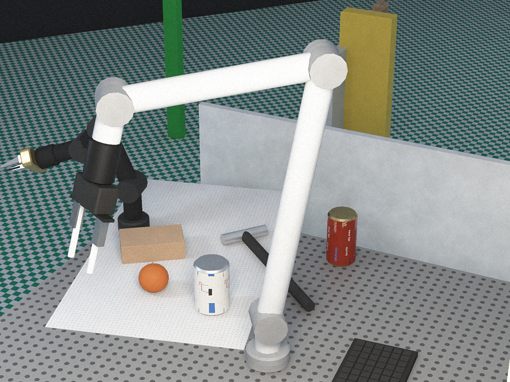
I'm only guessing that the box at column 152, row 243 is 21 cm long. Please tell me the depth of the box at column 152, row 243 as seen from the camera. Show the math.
Actual size ≈ 14.3 cm
Opposite edges: (120, 246), (184, 241)
Apparent size = √((184 - 120)² + (246 - 241)²) = 64 px
Focal length ≈ 1130 px
Depth = focal length · actual size / apparent size = 1130 · 14.3 / 64 = 252.5 cm
